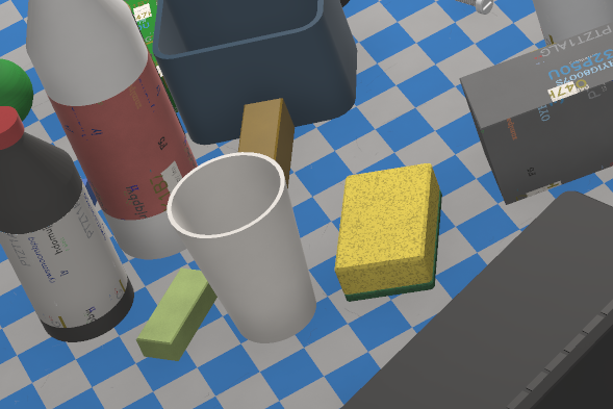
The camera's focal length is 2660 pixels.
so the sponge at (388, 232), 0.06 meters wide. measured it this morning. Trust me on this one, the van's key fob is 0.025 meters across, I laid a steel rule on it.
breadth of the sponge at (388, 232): 0.06 meters.
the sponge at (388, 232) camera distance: 1.6 meters.
